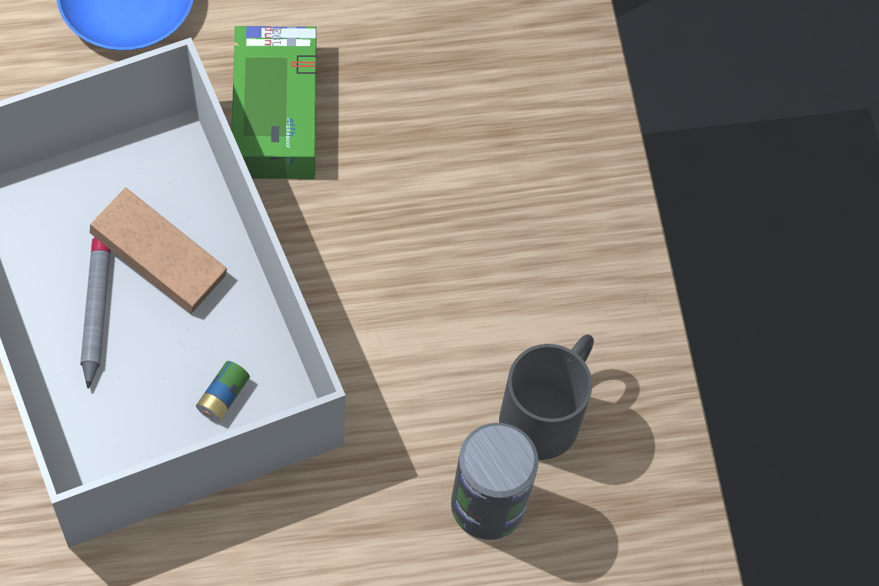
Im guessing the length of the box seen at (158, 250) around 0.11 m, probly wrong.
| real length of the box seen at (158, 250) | 0.13 m |
